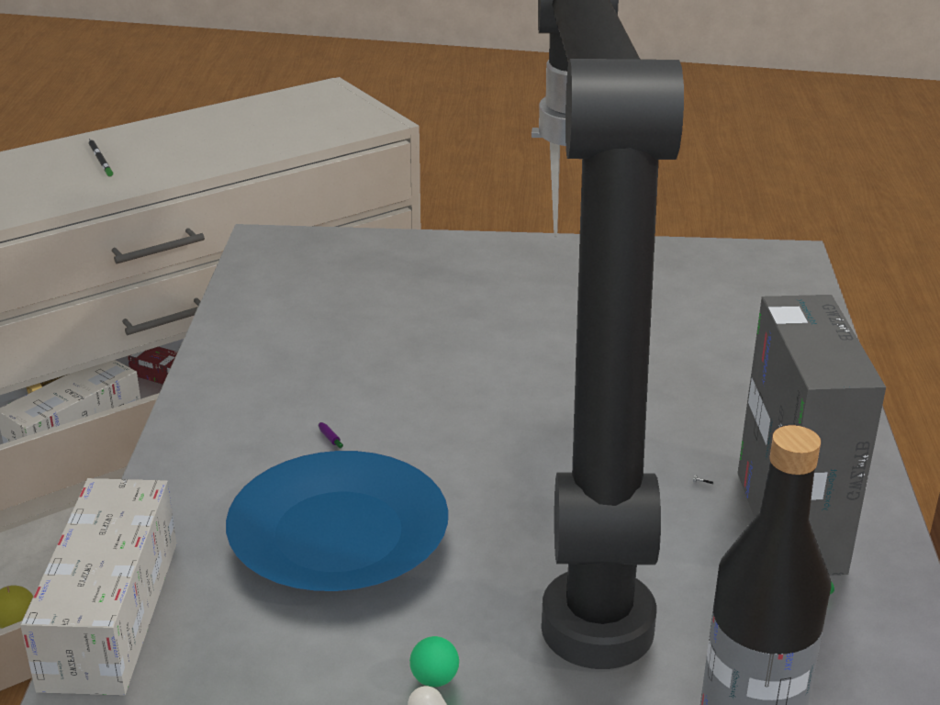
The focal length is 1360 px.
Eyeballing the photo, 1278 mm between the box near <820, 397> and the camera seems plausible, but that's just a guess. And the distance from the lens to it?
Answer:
Around 1103 mm
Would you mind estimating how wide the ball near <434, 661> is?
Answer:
Around 39 mm
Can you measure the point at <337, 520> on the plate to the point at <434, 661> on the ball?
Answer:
Around 233 mm
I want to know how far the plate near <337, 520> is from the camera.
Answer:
Around 1262 mm
